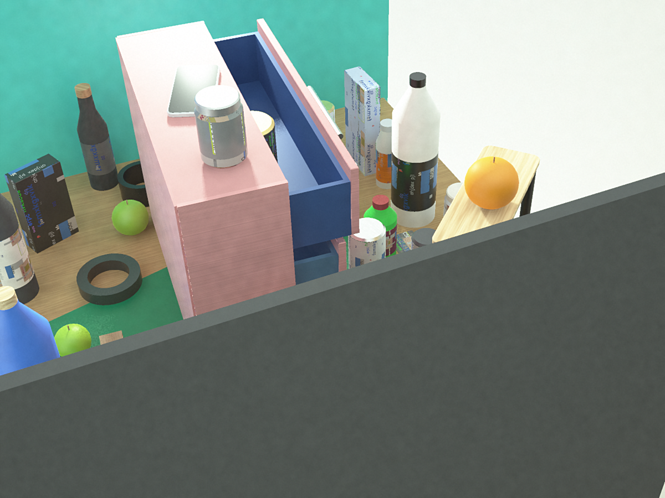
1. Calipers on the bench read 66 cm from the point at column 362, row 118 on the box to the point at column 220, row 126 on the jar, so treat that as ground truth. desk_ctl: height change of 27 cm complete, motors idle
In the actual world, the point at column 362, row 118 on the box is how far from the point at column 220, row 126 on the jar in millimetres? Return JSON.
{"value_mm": 660}
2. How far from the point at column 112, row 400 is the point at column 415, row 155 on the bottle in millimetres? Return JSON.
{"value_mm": 920}
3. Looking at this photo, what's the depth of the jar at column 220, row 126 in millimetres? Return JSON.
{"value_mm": 1208}
